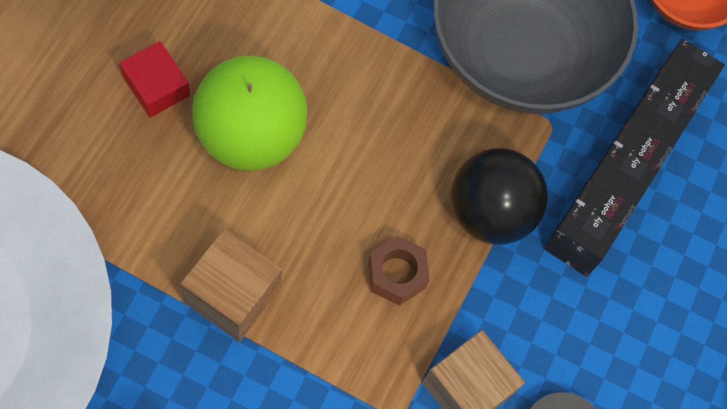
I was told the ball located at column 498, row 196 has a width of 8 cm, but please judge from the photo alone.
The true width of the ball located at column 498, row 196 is 6.5 cm.
